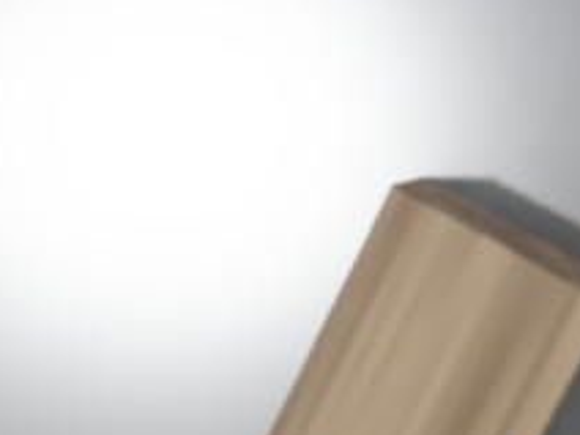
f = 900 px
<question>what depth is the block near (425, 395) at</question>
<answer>The scene depth at the block near (425, 395) is 0.117 m.</answer>
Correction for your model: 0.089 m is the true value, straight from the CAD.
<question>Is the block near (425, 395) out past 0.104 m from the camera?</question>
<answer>no</answer>
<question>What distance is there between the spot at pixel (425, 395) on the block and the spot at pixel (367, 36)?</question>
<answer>In the real scene, the spot at pixel (425, 395) on the block and the spot at pixel (367, 36) are separated by 0.04 m, point to point.</answer>
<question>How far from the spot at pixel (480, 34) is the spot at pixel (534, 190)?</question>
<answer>In the real scene, the spot at pixel (534, 190) and the spot at pixel (480, 34) are separated by 0.018 m, point to point.</answer>
